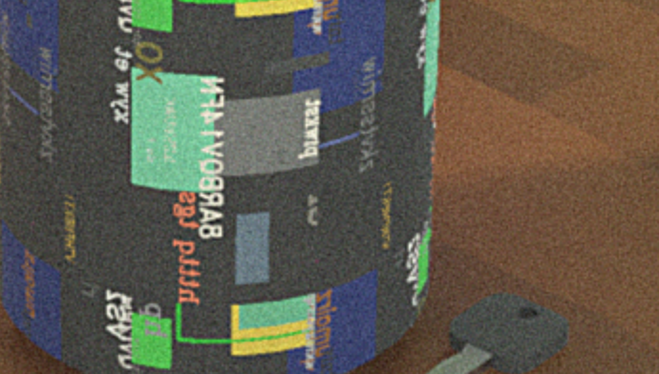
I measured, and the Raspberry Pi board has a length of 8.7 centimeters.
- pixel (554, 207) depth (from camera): 100.3 centimeters
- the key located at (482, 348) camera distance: 95.5 centimeters
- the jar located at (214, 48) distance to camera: 89.7 centimeters
